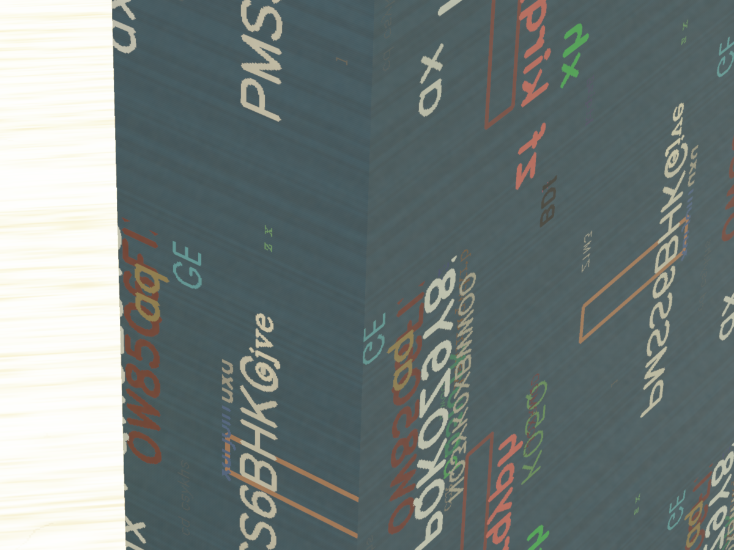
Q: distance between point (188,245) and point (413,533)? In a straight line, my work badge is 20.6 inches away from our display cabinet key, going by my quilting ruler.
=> Just about 2.7 inches.
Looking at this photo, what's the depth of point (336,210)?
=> Its depth is about 19.3 inches.
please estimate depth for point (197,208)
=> Looks like 20 inches.
